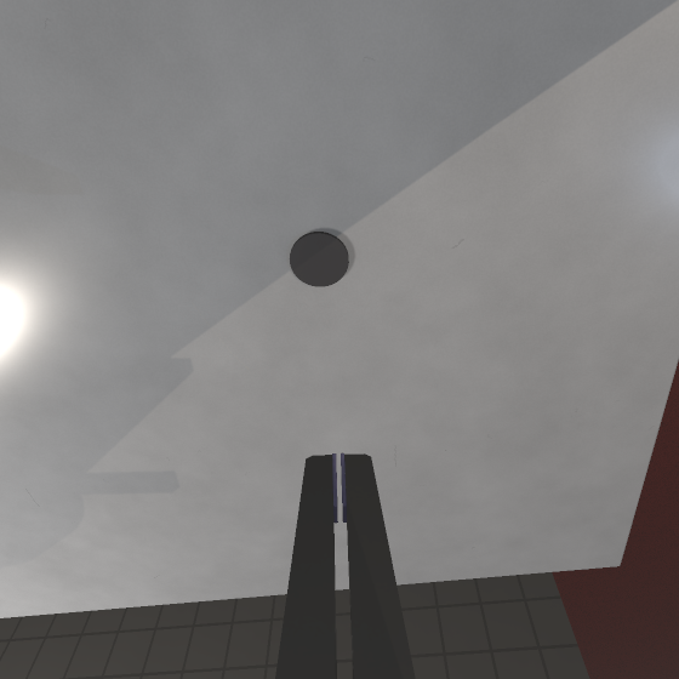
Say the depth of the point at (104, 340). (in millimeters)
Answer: 233mm.
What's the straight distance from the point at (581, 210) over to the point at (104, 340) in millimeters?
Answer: 219mm.
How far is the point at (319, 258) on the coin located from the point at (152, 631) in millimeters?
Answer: 612mm.
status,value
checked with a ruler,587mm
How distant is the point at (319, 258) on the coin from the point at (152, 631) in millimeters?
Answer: 587mm.
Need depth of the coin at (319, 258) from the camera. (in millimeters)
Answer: 197mm.
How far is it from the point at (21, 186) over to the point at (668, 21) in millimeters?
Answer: 228mm.
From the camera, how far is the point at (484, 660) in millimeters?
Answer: 499mm.
